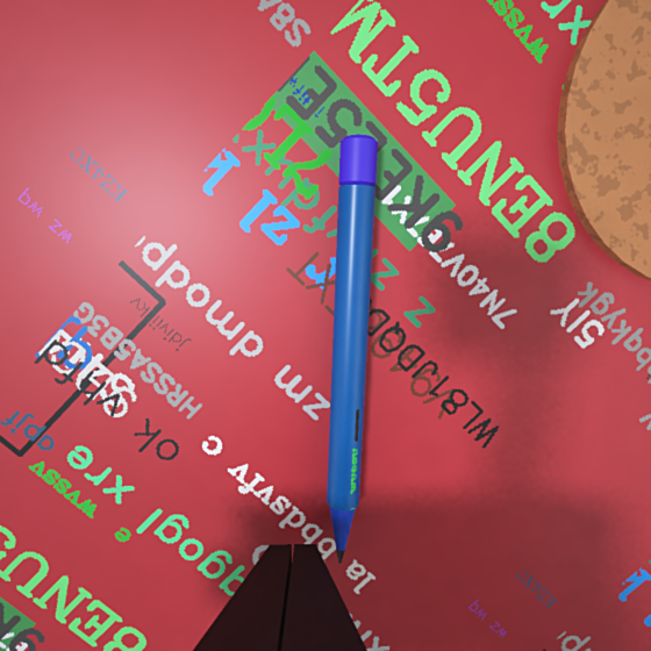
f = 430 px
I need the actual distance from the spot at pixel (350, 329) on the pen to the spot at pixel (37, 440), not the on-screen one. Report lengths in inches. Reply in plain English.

Somewhere around 4.1 inches.

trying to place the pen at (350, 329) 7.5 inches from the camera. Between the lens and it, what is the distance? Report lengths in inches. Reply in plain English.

It's roughly 4.8 inches from the lens.

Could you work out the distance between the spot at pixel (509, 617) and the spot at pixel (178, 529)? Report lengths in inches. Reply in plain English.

roughly 4.6 inches

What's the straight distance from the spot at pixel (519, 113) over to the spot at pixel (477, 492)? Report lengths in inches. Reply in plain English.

My estimate is 4.6 inches.

